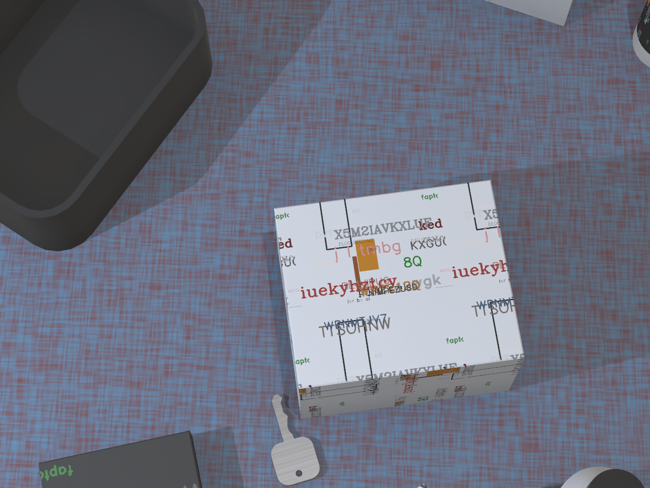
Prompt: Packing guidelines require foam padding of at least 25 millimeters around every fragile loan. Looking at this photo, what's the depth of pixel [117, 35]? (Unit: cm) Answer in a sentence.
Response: Its depth is about 97.6 cm.

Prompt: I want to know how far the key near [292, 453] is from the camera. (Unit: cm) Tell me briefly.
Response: Around 88.2 cm.

